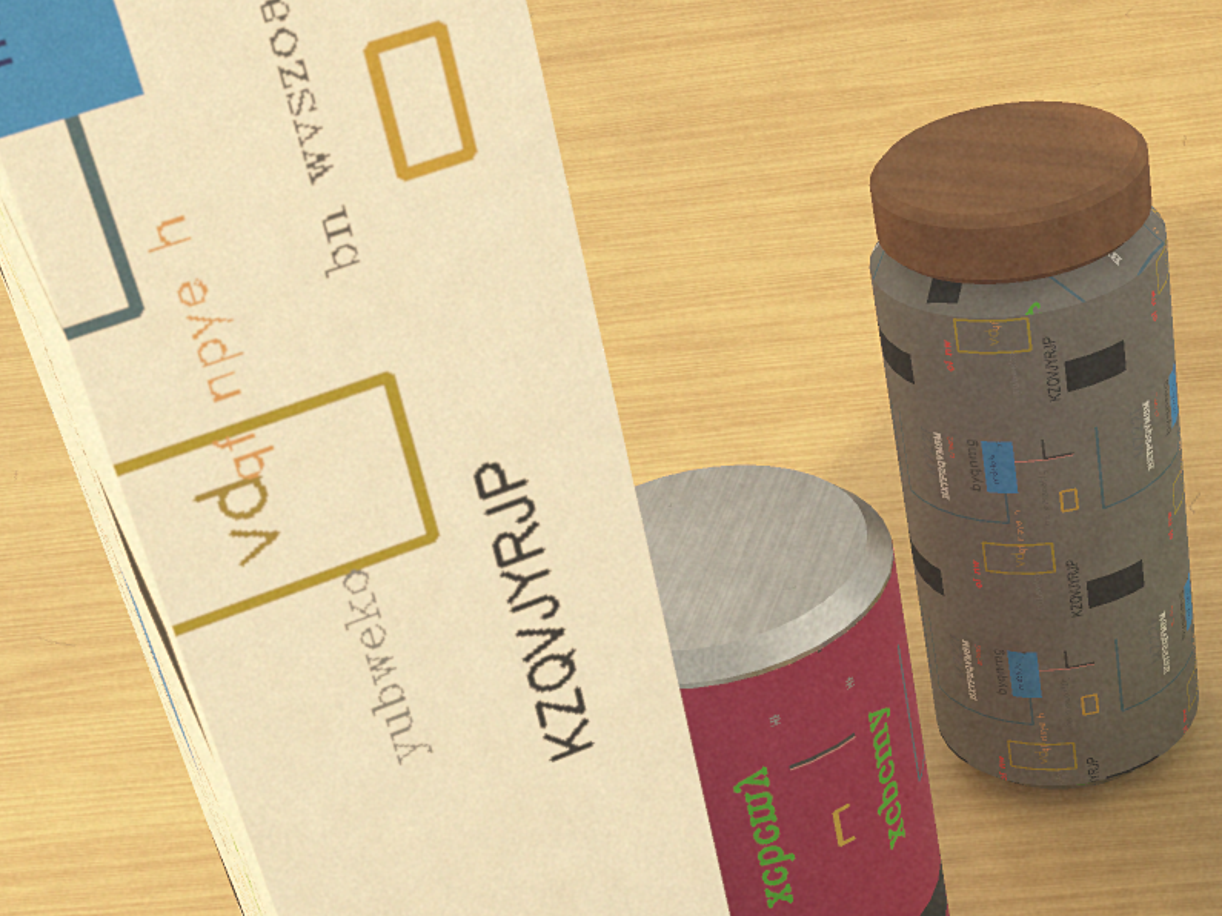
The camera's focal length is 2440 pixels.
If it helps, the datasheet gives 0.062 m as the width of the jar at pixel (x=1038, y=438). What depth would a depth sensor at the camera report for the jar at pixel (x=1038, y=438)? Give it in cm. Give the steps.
Real span = 6.2 cm (as stated)
Endpoints: (899, 455), (1179, 435)
Span in the image = √((1179 - 899)² + (455 - 435)²) = 281 px
Depth = focal length · real span / span in the image = 2440 · 6.2 / 281 = 53.8 cm
